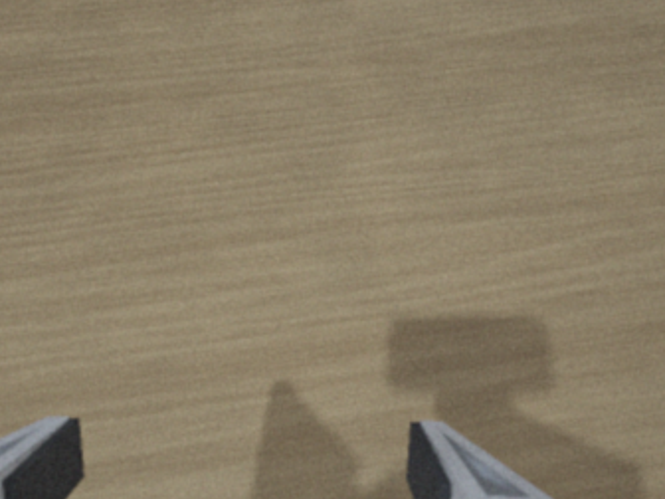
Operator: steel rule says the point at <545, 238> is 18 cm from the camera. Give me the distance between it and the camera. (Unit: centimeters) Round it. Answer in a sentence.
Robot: The camera is 18 cm from the point at <545, 238>.
